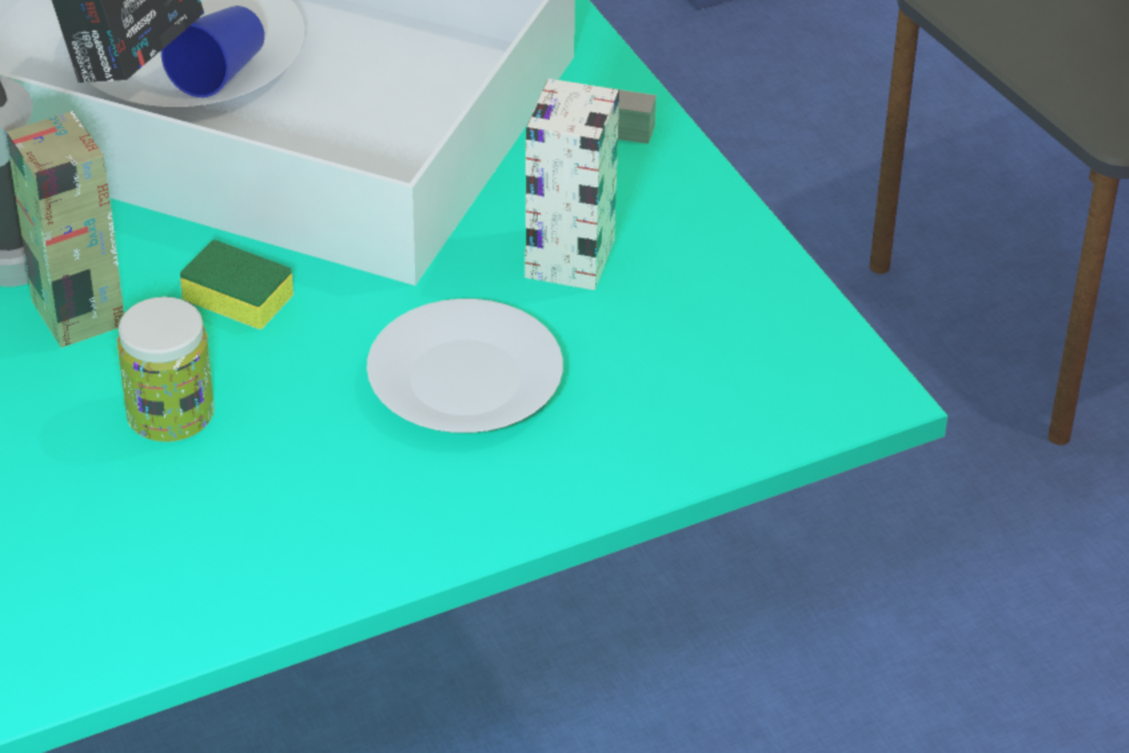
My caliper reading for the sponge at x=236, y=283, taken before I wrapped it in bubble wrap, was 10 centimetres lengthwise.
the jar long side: 13 centimetres
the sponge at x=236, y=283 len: 10 centimetres
